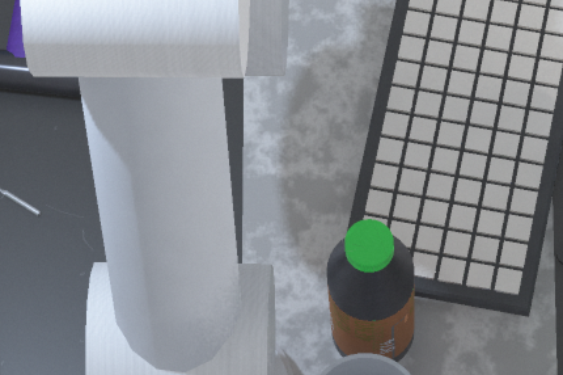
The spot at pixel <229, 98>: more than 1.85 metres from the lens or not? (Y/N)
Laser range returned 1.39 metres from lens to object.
N.
